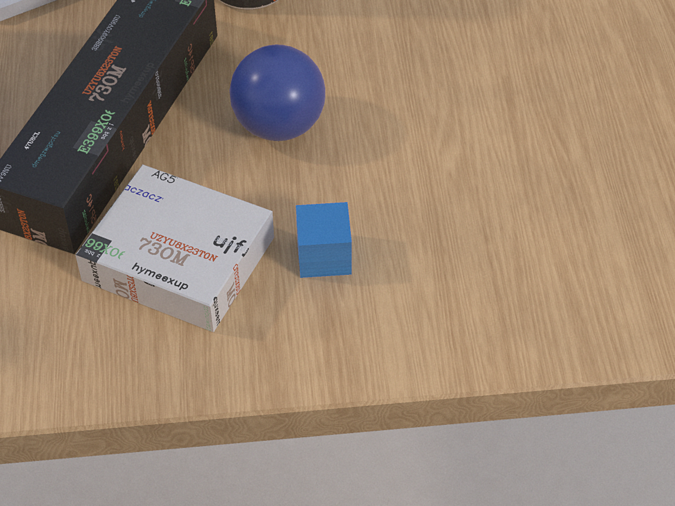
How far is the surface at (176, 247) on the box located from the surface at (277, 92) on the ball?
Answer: A straight line from the surface at (176, 247) on the box to the surface at (277, 92) on the ball would be 111 millimetres long.
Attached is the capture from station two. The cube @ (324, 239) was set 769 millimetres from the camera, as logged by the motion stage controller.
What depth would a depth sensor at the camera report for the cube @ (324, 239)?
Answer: The camera is separated from the cube @ (324, 239) by 769 millimetres.
